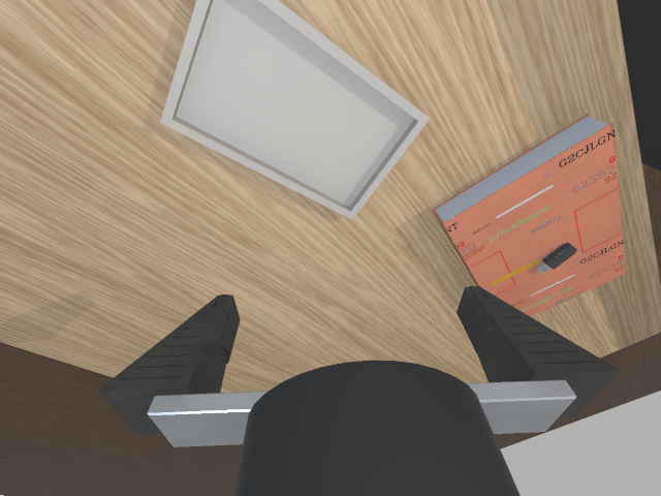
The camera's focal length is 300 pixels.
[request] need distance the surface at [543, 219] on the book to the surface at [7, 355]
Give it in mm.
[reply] 2473mm
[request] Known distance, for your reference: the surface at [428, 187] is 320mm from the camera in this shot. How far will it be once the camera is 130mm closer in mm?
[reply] 190mm
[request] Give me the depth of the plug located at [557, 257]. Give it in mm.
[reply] 354mm
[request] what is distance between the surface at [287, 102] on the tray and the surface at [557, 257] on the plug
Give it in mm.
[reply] 348mm
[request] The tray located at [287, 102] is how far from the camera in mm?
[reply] 251mm
